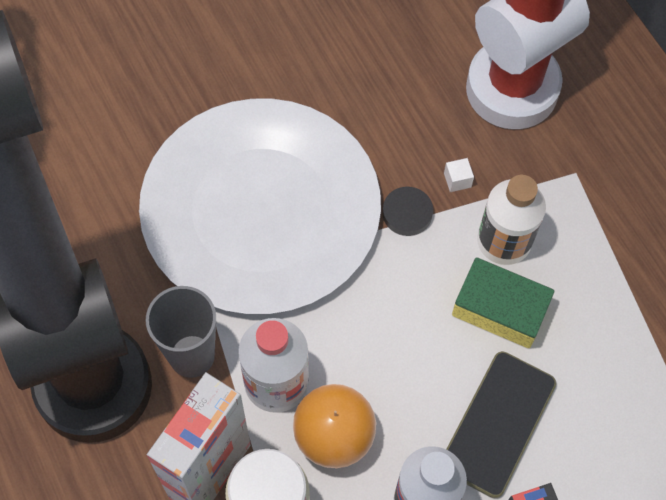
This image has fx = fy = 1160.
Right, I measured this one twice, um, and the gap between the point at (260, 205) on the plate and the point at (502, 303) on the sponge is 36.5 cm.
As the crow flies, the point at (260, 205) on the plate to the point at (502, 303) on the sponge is 36.5 cm.
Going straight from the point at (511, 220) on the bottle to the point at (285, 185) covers 33.6 cm.
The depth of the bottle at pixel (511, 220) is 149.3 cm.
